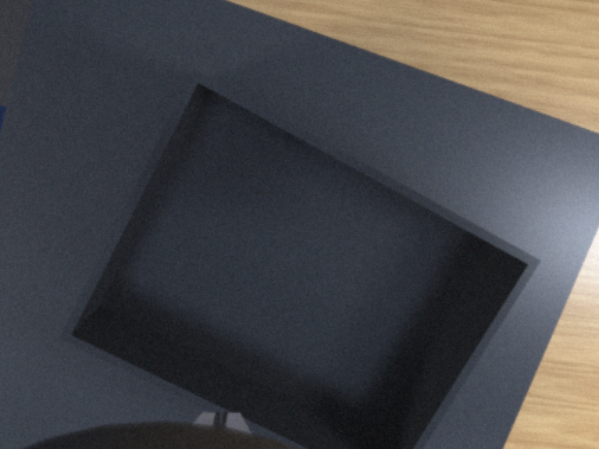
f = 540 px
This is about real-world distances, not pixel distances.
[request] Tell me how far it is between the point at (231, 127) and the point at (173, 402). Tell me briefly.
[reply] Around 253 millimeters.
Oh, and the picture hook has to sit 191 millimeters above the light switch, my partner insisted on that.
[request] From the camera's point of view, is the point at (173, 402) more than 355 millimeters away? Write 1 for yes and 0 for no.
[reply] 1
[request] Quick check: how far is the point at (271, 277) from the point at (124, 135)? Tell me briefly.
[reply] roughly 172 millimeters
